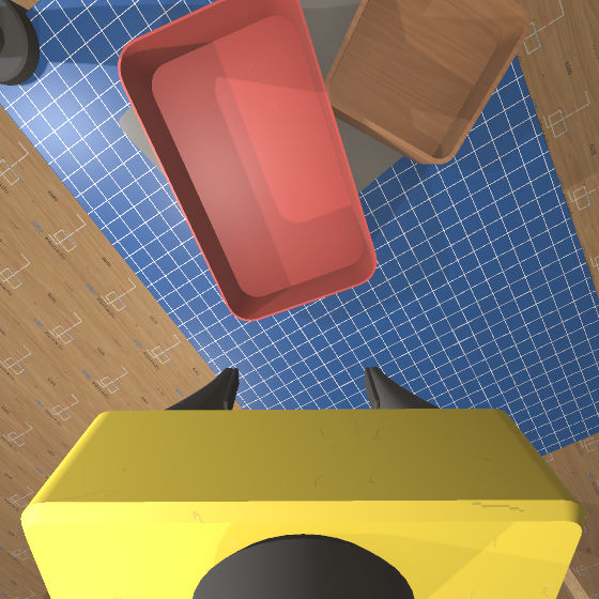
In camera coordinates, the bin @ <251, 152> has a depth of 46 centimeters.
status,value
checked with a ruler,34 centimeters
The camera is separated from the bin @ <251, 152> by 34 centimeters.
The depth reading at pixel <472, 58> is 31 centimeters.
